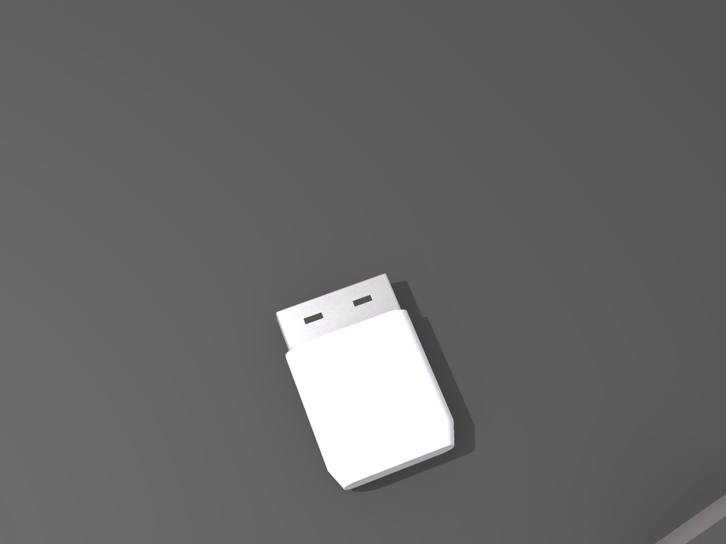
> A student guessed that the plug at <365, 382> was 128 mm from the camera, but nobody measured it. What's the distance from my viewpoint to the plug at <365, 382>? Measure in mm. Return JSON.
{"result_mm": 244}
